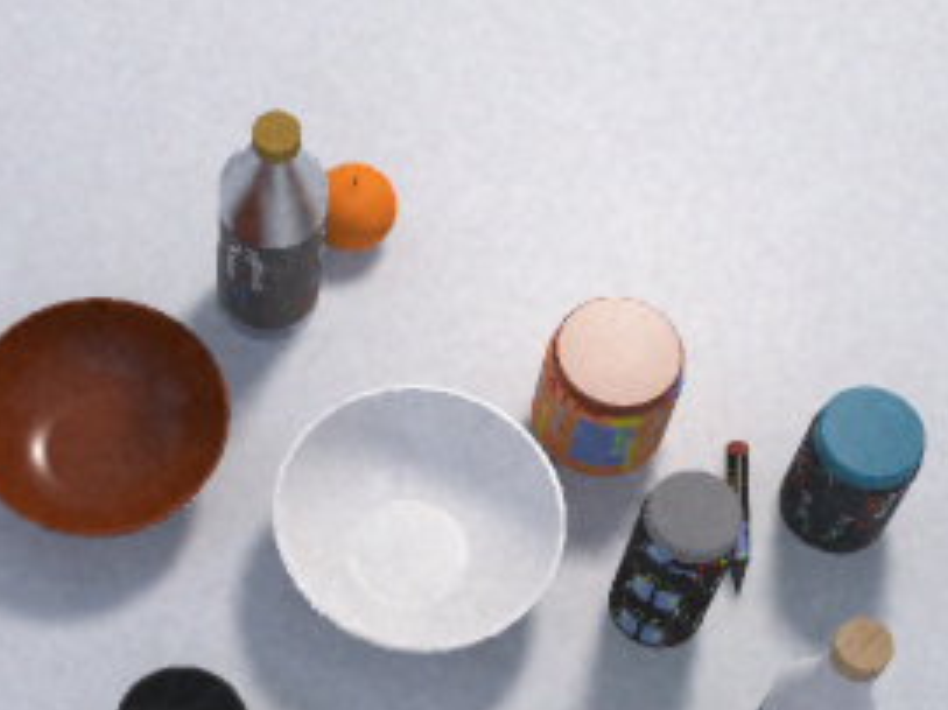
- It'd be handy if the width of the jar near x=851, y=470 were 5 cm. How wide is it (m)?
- 0.07 m, roughly.
